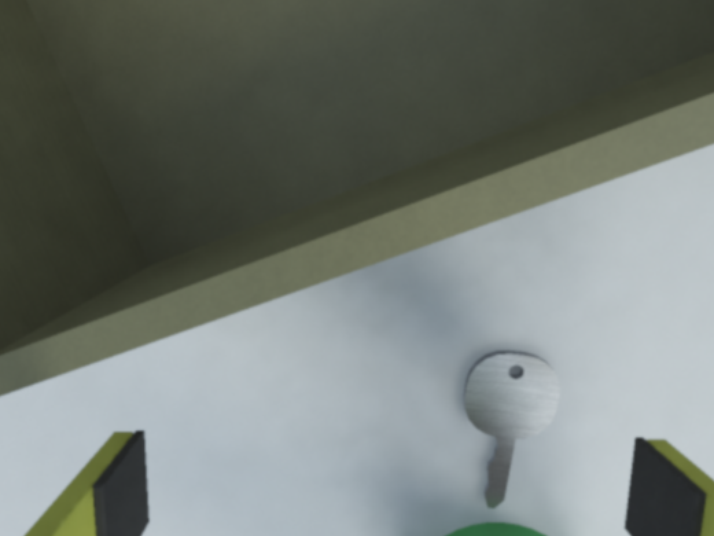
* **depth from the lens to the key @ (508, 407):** 6.2in
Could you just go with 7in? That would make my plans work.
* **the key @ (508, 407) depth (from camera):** 6.2in
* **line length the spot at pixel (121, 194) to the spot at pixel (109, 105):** 0.9in
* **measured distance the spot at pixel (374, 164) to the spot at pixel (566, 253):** 2.1in
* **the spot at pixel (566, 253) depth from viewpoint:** 5.9in
